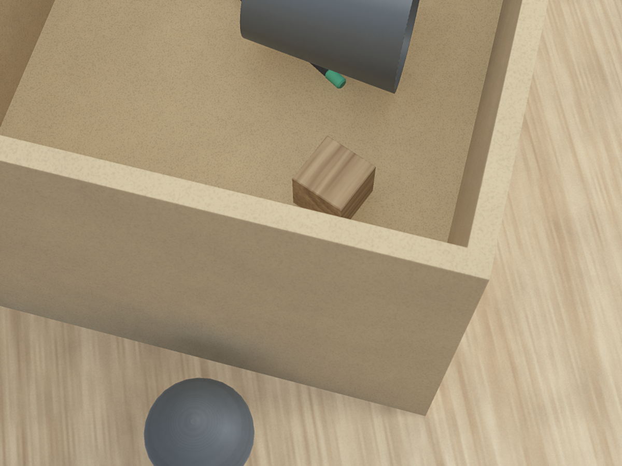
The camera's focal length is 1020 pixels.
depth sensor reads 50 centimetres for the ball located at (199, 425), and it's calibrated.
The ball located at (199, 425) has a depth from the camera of 50 centimetres.
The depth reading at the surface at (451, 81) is 63.6 centimetres.
